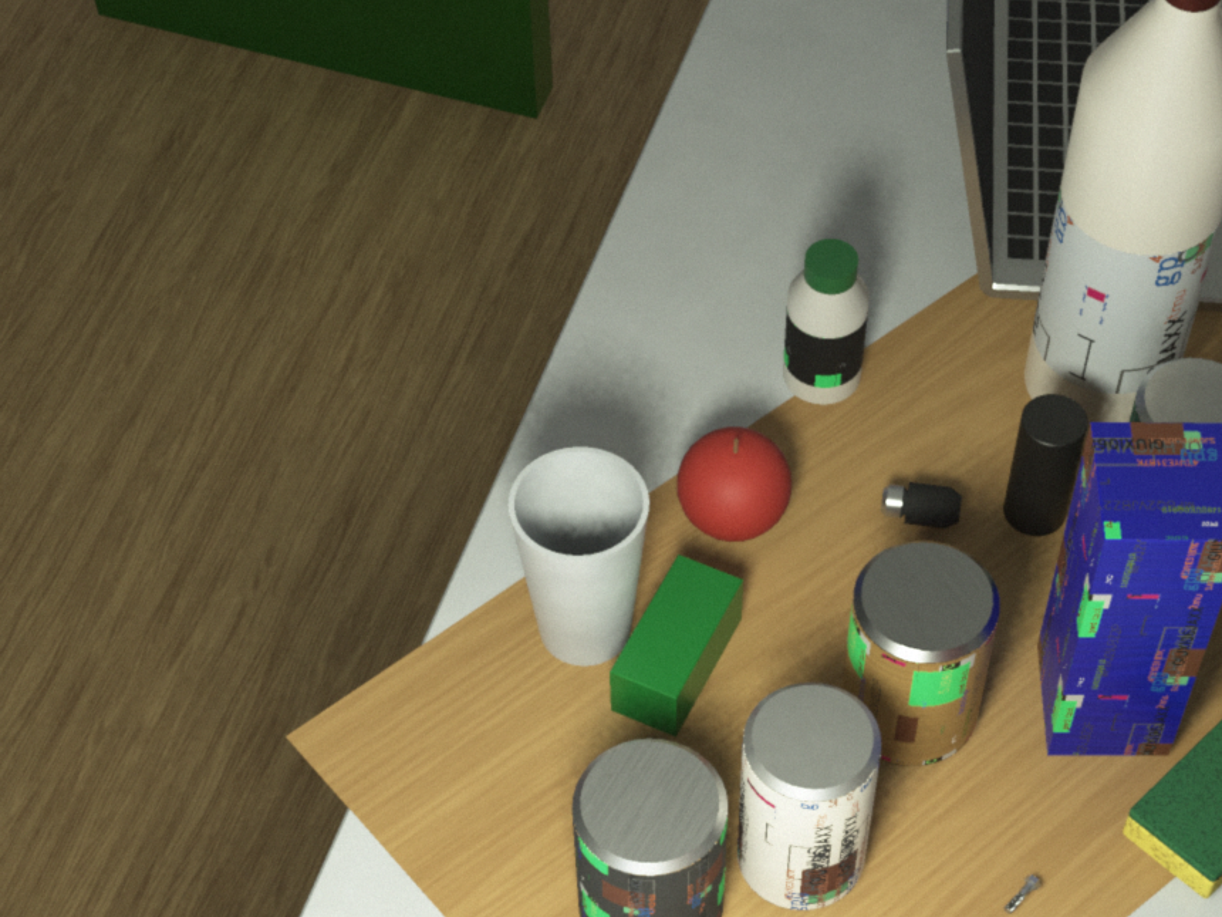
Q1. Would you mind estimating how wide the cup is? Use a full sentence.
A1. The width of the cup is 2.5 inches.

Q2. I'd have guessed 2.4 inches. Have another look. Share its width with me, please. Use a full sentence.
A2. Edge to edge, the cup spans 2.5 inches.

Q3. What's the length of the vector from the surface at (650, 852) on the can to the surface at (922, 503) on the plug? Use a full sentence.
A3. The segment joining the surface at (650, 852) on the can and the surface at (922, 503) on the plug has a length of 12.6 inches.

